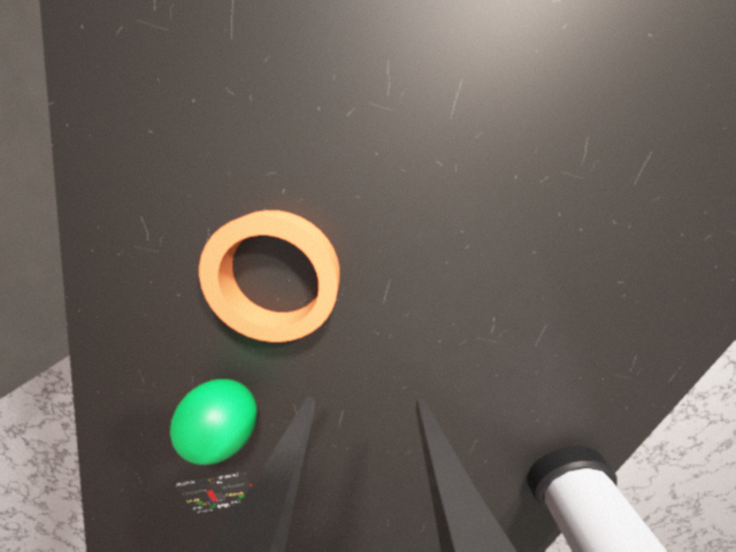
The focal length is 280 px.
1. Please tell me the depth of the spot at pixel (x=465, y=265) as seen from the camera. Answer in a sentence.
The spot at pixel (x=465, y=265) has a depth from the camera of 236 millimeters.
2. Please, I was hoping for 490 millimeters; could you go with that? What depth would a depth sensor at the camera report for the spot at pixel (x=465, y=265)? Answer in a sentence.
The depth of the spot at pixel (x=465, y=265) is 236 millimeters.
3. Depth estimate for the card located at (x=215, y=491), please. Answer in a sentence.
The card located at (x=215, y=491) is at a depth of 333 millimeters.
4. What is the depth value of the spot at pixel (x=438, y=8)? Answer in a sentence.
The camera sees the spot at pixel (x=438, y=8) at a depth of 175 millimeters.
